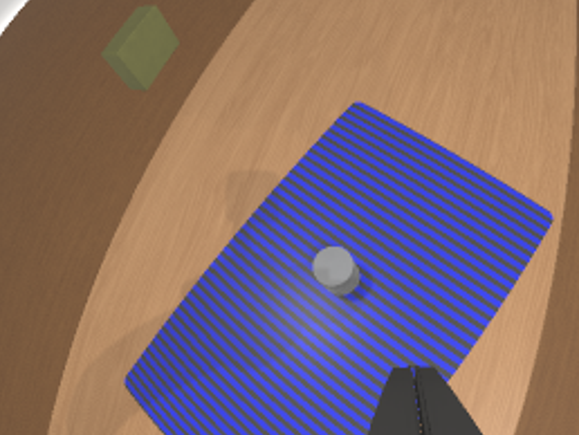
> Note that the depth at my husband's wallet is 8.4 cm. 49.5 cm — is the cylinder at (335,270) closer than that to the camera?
Yes.
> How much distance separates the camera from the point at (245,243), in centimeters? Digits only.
47.1
